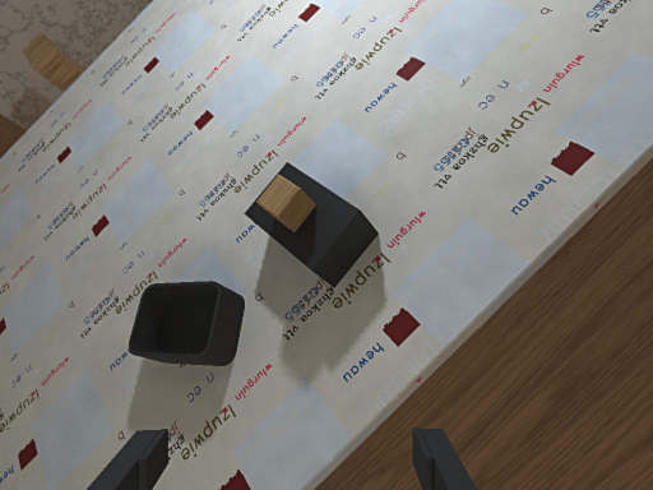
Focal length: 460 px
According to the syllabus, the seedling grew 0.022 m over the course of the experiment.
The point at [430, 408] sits 1.209 m from the camera.
